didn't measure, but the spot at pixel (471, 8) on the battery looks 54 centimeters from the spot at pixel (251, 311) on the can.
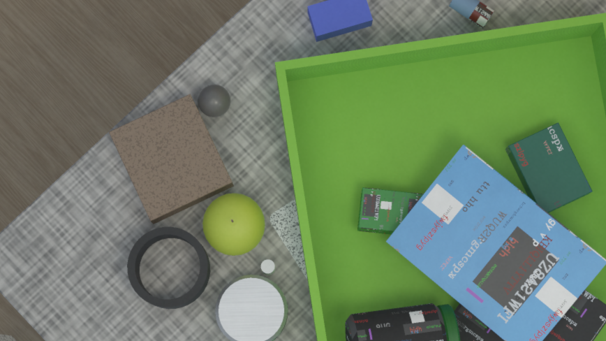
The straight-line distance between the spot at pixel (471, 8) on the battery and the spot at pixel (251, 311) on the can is 45 centimeters.
